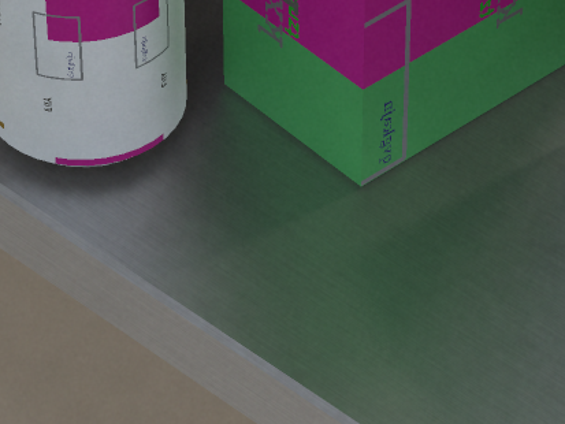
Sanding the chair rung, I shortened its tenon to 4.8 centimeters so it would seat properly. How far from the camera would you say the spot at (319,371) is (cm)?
94.1

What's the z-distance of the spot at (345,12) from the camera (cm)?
95.8

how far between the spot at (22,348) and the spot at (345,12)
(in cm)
89.6

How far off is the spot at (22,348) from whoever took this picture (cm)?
183

